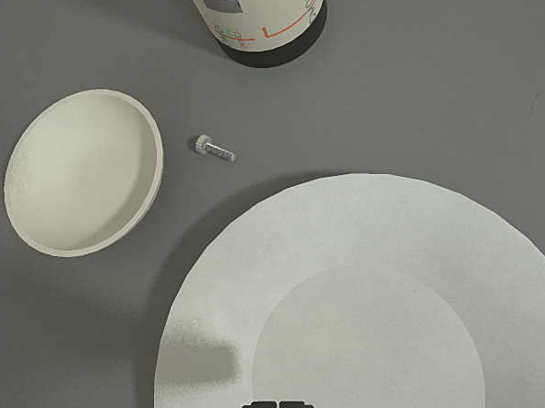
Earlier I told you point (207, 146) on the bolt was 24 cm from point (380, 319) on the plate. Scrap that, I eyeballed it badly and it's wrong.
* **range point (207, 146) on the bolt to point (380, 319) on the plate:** 11.9 cm.
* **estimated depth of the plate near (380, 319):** 17.3 cm.
